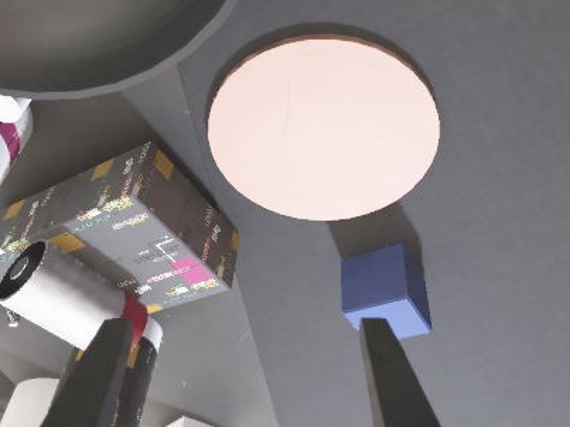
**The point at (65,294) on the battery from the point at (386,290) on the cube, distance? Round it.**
6 inches

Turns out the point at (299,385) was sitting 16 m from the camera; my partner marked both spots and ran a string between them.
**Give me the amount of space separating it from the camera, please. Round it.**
I think there's been a mix-up: it looks like 16 inches, not 16 m.

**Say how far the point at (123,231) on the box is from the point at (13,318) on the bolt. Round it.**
7 inches

